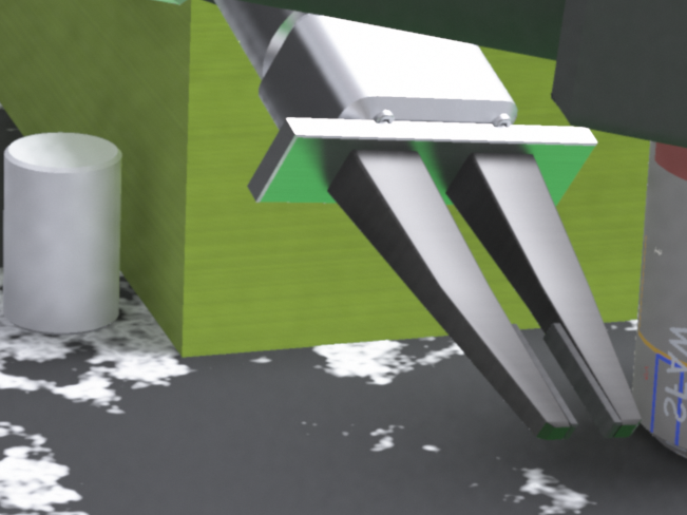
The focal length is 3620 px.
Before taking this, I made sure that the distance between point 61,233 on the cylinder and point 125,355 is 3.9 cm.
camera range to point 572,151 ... 77.6 cm
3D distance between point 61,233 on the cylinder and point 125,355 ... 3.9 cm
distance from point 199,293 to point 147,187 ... 4.6 cm
